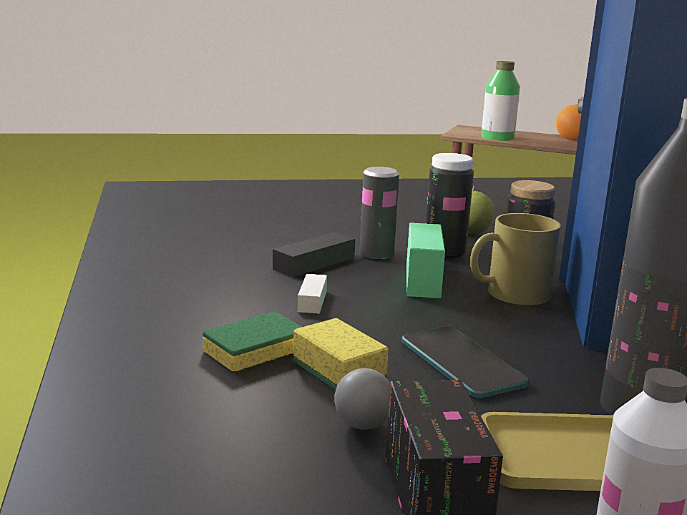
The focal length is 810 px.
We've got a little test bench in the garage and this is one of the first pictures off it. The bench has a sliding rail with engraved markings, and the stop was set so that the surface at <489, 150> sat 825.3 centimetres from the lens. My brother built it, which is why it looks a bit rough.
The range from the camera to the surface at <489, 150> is 825.3 centimetres.
